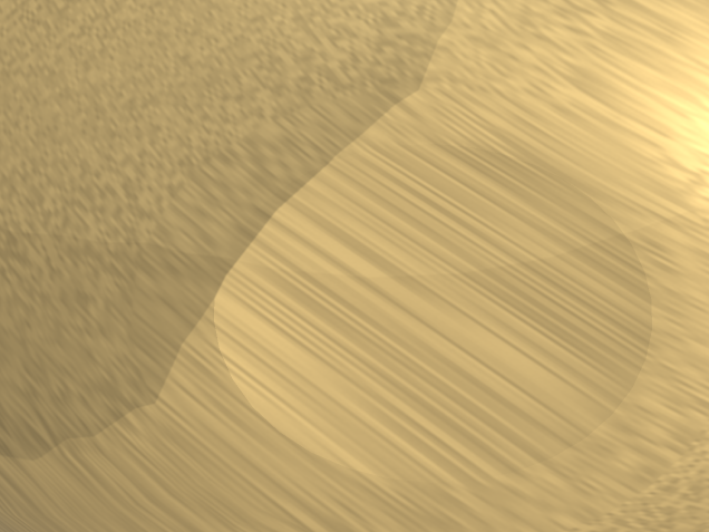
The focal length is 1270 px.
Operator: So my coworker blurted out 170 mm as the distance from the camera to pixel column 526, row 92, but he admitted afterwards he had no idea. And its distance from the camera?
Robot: 266 mm
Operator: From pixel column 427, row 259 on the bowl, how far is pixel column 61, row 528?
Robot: 93 mm
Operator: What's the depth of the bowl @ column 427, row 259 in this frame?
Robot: 240 mm
